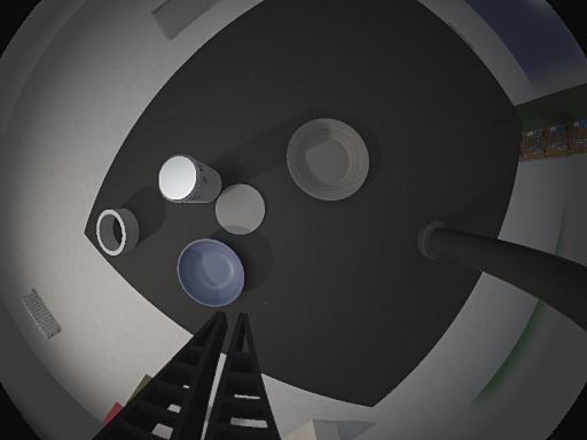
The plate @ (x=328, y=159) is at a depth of 14.7 inches.
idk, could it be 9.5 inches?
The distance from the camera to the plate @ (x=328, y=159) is 14.7 inches.
